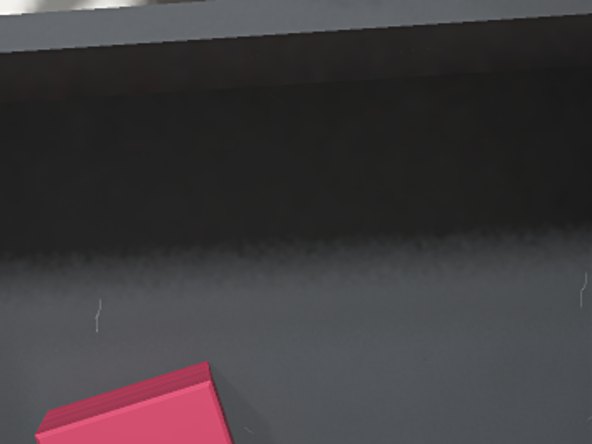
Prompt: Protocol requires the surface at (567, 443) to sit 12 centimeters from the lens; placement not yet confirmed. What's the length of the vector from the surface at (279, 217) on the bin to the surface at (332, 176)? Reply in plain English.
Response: ~1.5 centimeters

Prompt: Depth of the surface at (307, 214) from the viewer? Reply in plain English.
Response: Approximately 17.3 centimeters.

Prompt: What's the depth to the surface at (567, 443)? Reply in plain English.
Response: 18.5 centimeters.

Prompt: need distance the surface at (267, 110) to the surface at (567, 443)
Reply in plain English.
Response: That's roughly 10 centimeters.

